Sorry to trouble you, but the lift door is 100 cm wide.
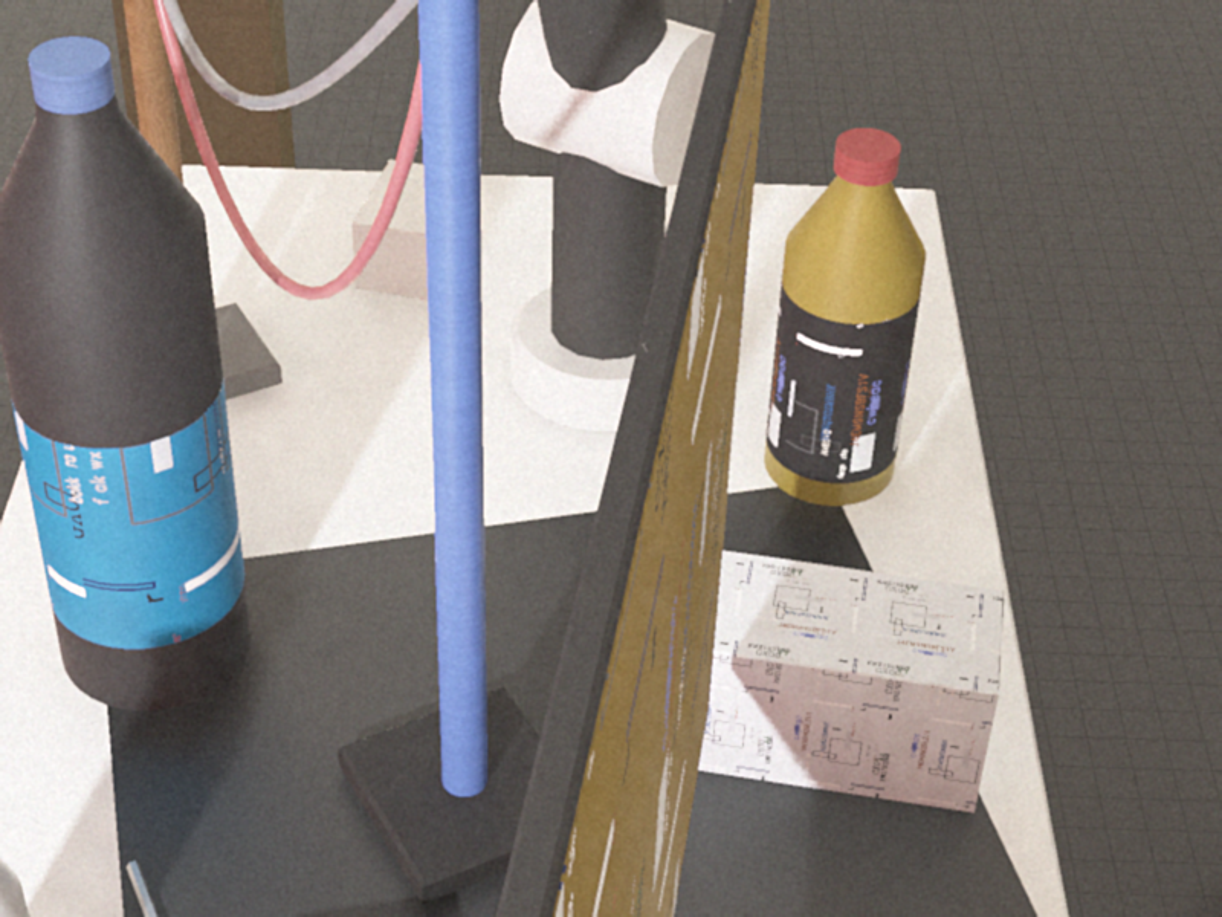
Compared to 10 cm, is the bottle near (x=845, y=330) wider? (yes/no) No.
